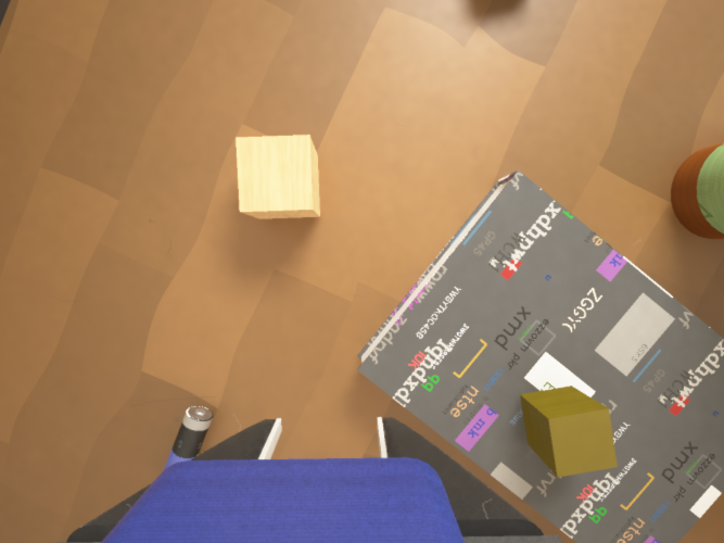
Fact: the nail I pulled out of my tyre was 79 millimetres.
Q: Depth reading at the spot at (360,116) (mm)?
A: 192 millimetres
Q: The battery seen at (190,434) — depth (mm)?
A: 185 millimetres
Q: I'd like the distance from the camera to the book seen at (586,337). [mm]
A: 176 millimetres
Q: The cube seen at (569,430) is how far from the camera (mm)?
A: 152 millimetres
